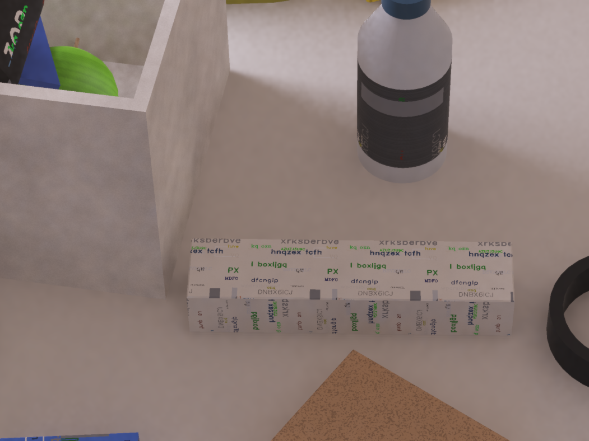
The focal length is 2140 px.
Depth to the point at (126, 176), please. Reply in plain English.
The distance from the camera to the point at (126, 176) is 123 cm.
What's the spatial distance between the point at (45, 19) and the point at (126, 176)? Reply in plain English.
The vector from the point at (45, 19) to the point at (126, 176) has a length of 23 cm.
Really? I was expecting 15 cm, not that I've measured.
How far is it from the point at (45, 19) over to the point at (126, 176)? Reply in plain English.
The direct distance between the point at (45, 19) and the point at (126, 176) works out to 23 cm.
